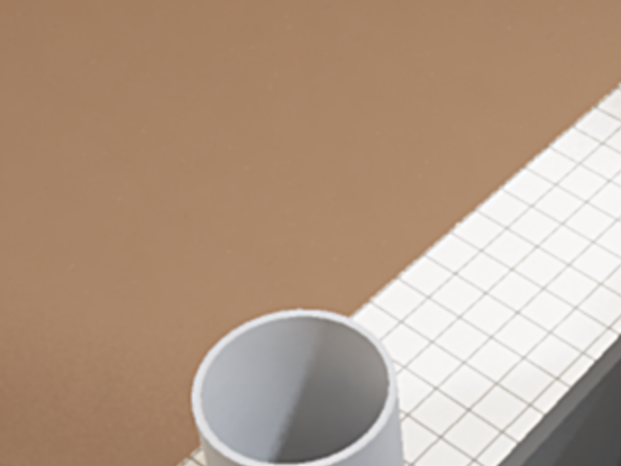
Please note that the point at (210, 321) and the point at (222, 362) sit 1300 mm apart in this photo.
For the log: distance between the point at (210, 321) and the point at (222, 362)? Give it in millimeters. 1300 mm
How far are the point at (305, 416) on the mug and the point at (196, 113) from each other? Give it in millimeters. 1517 mm
